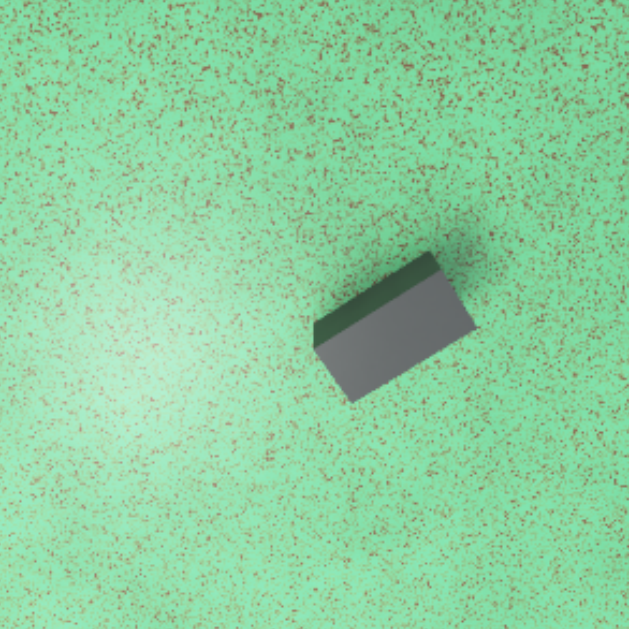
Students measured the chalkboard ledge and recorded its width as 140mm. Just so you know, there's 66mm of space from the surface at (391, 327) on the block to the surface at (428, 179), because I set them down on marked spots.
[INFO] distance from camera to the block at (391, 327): 317mm
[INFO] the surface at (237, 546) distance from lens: 388mm
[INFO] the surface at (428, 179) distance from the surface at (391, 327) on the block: 66mm
